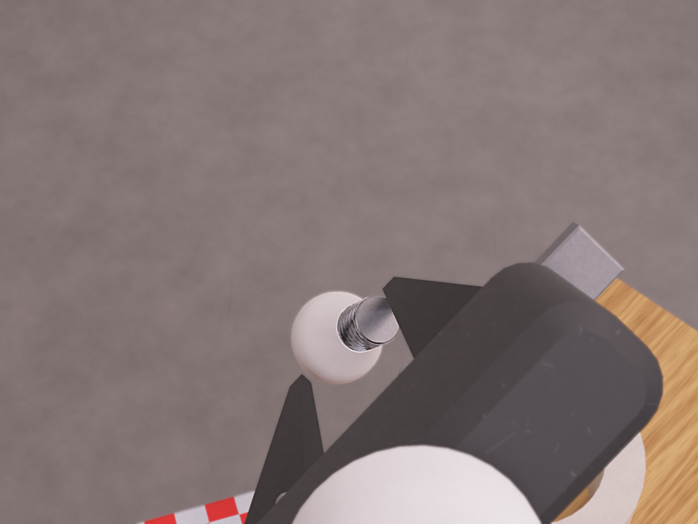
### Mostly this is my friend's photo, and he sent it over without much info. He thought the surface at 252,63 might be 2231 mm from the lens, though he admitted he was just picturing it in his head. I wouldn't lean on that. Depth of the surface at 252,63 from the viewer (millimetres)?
1861

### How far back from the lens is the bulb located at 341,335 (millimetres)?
359

